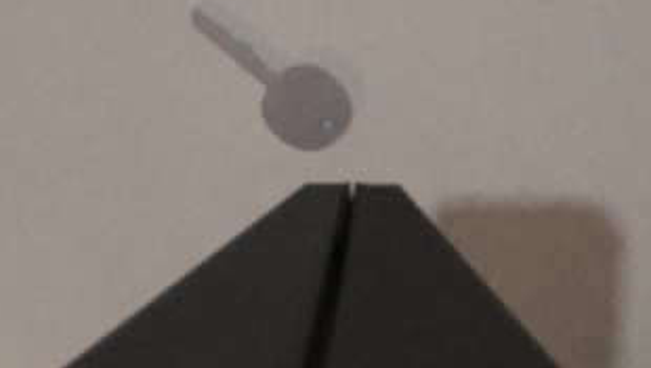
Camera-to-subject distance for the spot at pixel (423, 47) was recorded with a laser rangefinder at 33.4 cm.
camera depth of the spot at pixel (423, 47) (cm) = 33.4
